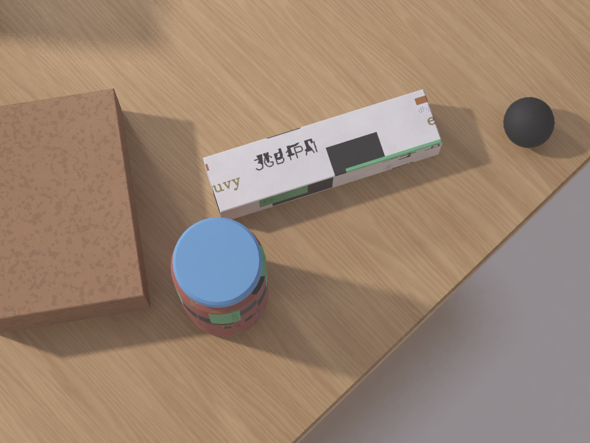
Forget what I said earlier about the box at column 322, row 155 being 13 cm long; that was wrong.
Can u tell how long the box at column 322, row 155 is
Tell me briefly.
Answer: The span of the box at column 322, row 155 along its longest direction is 17.9 cm.
